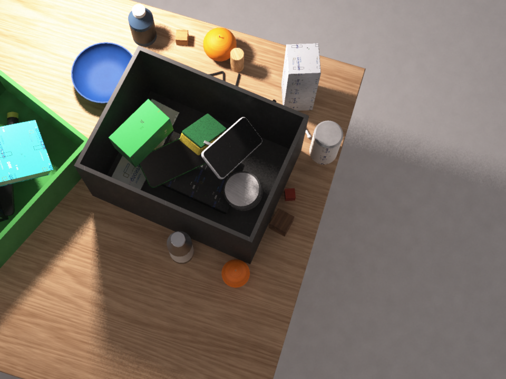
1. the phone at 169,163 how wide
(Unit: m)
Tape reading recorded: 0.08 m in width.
0.08 m
